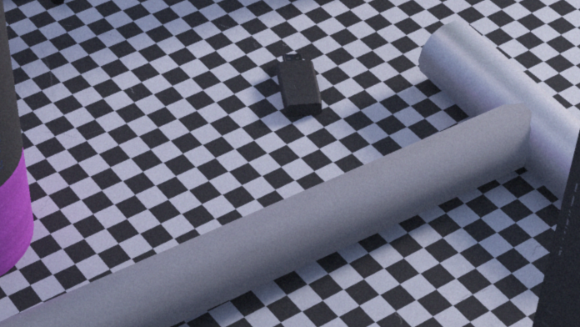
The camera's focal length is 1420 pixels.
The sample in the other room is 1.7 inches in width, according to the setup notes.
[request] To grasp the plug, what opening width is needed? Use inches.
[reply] 0.6
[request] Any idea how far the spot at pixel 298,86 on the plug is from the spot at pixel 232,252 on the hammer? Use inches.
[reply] 4.4
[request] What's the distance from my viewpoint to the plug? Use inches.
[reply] 22.3
